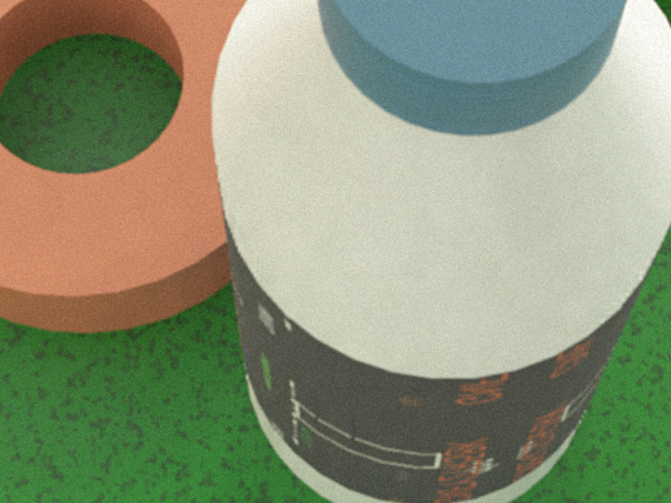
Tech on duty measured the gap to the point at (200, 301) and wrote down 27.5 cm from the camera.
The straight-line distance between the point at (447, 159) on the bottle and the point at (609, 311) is 3.3 cm.
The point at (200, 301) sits 27.5 cm from the camera.
